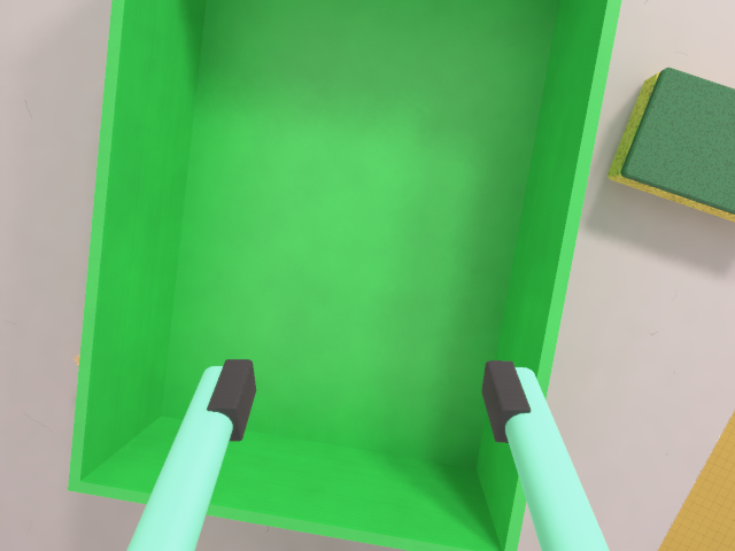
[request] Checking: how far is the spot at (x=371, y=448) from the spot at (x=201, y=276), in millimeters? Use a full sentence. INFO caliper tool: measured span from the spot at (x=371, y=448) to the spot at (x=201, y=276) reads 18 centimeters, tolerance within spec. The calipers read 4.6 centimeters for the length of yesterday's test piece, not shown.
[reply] A straight line from the spot at (x=371, y=448) to the spot at (x=201, y=276) would be 180 mm long.
